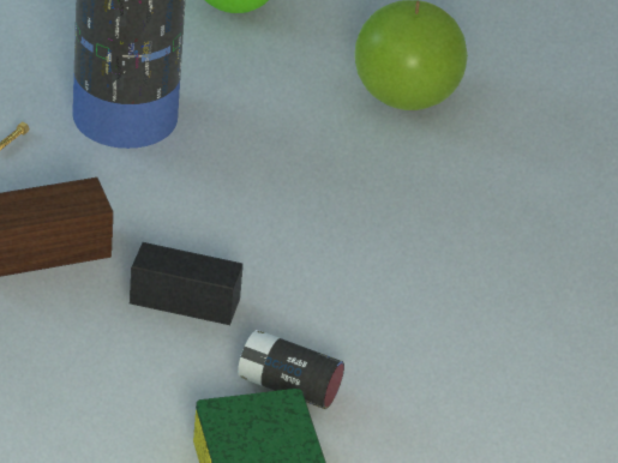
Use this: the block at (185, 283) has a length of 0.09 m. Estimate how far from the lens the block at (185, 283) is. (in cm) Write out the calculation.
Real span ≈ 9.0 cm (as stated)
Edges: (131, 271), (239, 295)
Span in pixels = √((239 - 131)² + (295 - 271)²) = 111 px
Focal length ≈ 2630 px
Distance from the camera = focal length · real span / span in pixels = 2630 · 9.0 / 111 = 213.2 cm
